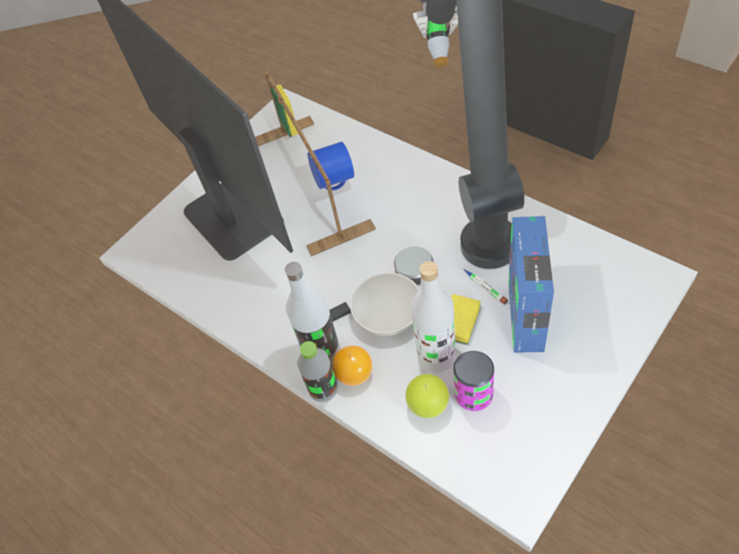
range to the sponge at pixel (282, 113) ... 1.7 m
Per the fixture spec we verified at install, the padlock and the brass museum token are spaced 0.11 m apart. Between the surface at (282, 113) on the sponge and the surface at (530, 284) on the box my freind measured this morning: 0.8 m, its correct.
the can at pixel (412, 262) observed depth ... 1.6 m
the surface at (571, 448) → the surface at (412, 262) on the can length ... 0.5 m
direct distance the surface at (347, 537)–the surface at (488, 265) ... 1.1 m
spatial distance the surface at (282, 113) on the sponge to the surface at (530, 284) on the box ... 0.8 m
